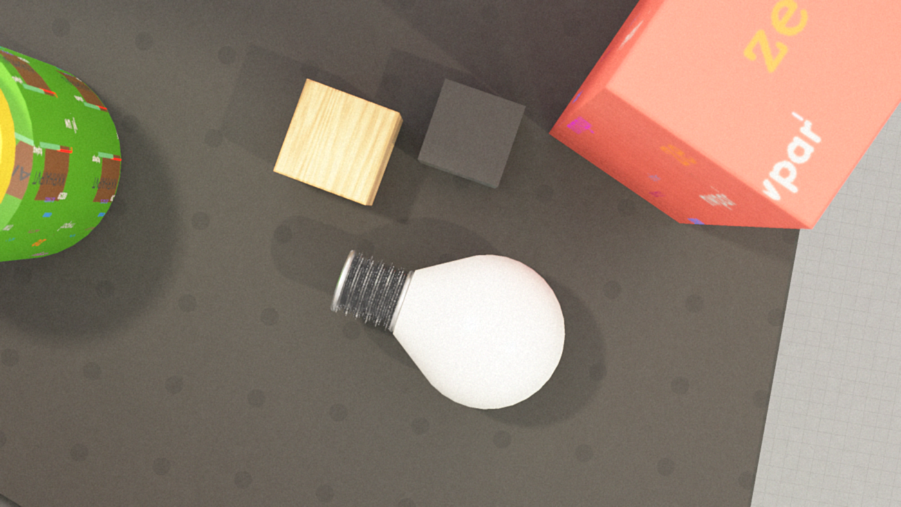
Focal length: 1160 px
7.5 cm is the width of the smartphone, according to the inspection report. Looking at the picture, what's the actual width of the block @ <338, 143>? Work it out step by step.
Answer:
Distance from the camera ≈ 44.0 cm
Edges: (290, 124), (387, 160)
Apparent size = √((387 - 290)² + (160 - 124)²) = 103 px
Physical size = distance from the camera × apparent size / focal length = 44.0 × 103 / 1160 = 3.9 cm
